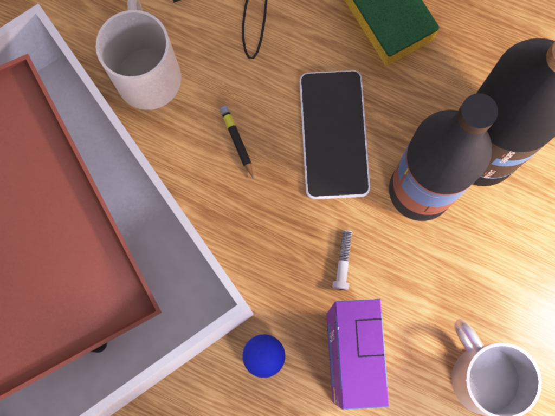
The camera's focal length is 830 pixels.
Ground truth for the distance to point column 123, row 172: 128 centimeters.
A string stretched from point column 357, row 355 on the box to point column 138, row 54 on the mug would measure 62 centimeters.
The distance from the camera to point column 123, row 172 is 128 centimeters.
